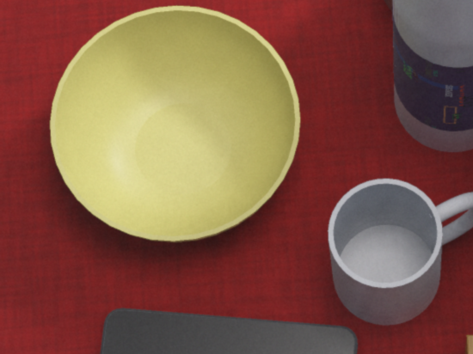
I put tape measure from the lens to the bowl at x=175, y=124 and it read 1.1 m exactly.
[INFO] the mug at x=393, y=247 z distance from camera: 1.08 m
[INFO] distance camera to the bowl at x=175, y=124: 1.1 m
